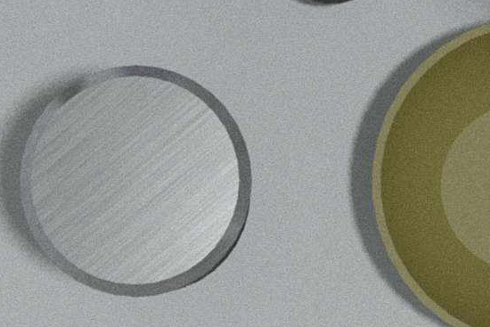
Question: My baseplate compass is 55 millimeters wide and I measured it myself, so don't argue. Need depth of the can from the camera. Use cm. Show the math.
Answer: Actual size ≈ 7.4 cm
Edge pixels: (23, 209), (248, 153)
Size in pixels = √((248 - 23)² + (209 - 153)²) = 232 px
Focal length ≈ 1740 px
Depth = focal length × actual size / size in pixels = 1740 × 7.4 / 232 = 55.5 cm
